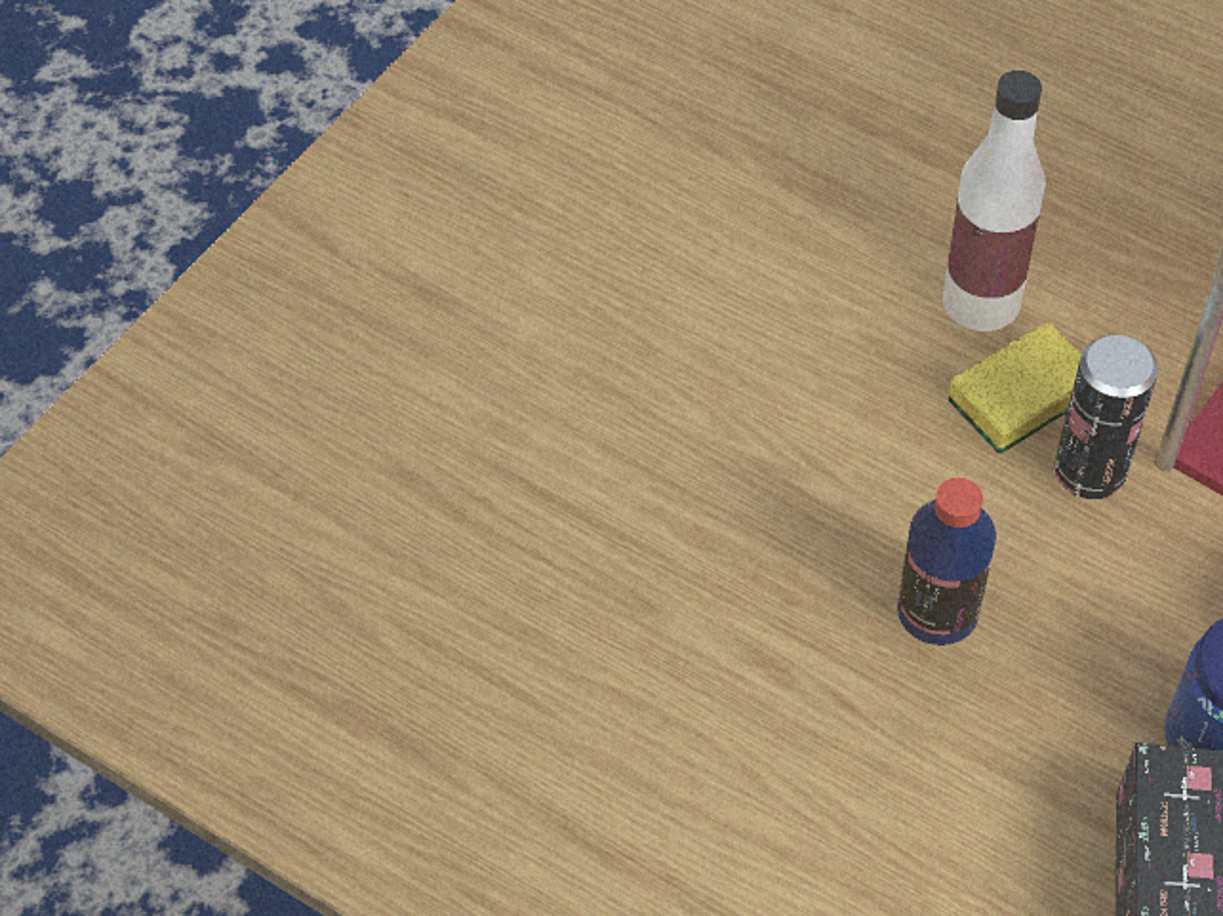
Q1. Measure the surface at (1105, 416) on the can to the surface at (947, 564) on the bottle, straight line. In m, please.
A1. 0.16 meters

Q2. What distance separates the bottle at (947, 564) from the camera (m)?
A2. 1.43 meters

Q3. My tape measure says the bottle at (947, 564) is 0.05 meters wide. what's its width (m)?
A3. 0.05 meters

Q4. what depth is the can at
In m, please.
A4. 1.39 meters

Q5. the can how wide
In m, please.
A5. 0.05 meters

